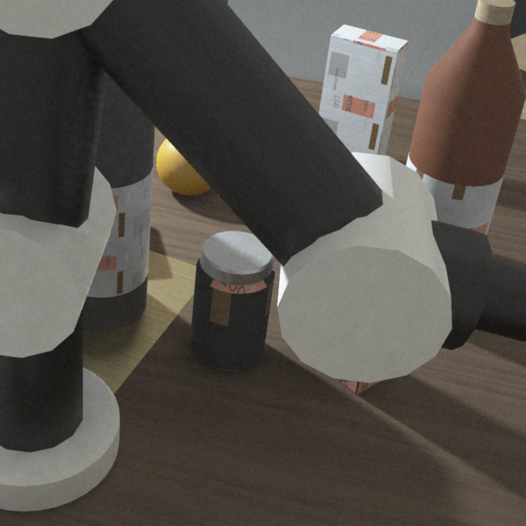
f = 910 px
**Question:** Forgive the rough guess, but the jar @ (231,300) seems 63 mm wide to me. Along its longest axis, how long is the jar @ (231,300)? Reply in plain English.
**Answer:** 123 mm.

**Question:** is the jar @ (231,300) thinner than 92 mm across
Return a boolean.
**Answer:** True

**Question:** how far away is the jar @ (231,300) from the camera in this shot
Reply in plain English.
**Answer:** 765 mm.

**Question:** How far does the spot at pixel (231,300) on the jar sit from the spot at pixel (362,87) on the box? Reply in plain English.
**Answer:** Just about 416 mm.

